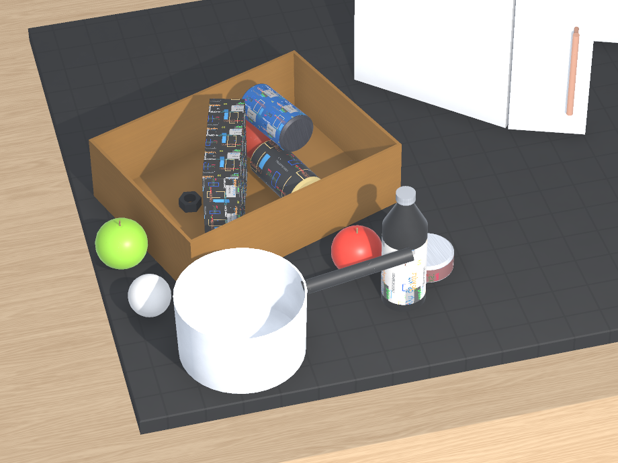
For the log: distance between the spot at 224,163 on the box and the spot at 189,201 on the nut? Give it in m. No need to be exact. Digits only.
0.2
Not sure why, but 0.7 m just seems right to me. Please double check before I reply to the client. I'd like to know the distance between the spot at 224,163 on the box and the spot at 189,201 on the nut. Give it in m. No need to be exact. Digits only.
0.2
